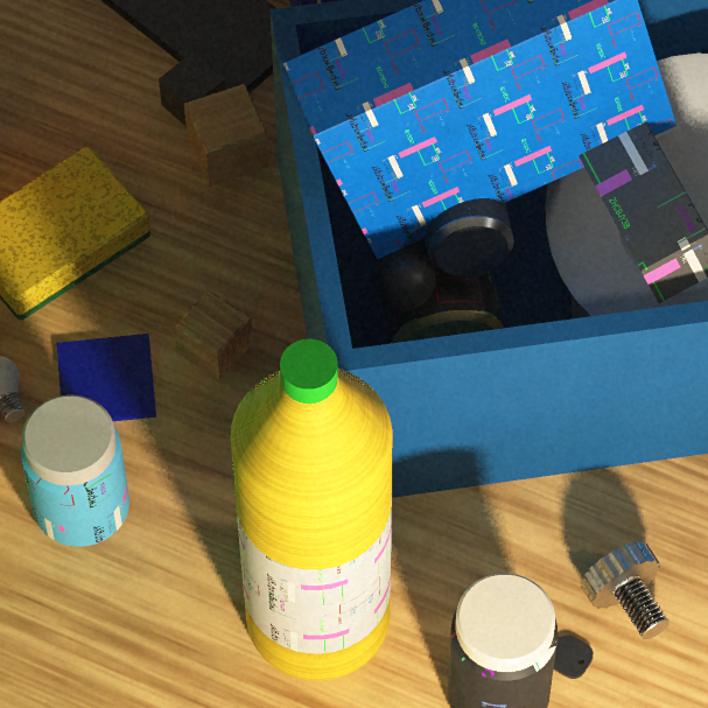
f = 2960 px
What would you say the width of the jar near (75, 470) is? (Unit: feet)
0.2 feet.
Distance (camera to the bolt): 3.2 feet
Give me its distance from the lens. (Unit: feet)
3.2 feet.
